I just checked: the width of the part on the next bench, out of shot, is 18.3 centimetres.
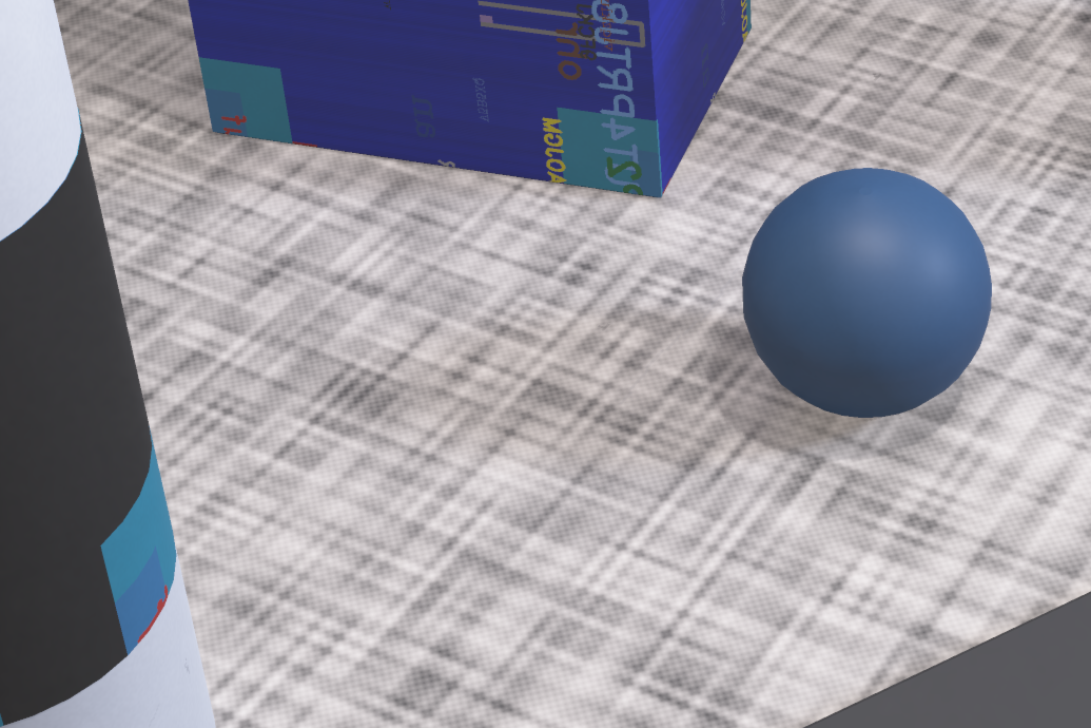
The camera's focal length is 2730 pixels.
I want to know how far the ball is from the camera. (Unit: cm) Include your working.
Actual size ≈ 4.2 cm
Edge pixels: (742, 292), (991, 292)
Apparent size = 991 - 742 = 249 px
Distance = focal length * actual size / apparent size = 2730 * 4.2 / 249 = 46.0 cm
